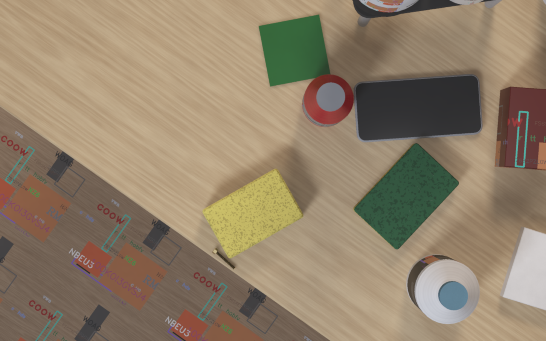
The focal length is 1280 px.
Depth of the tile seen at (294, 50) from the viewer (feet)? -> approx. 4.9 ft
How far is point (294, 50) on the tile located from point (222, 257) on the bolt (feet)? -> approx. 0.8 ft
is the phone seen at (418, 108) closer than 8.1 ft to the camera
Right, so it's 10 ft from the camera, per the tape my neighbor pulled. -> no
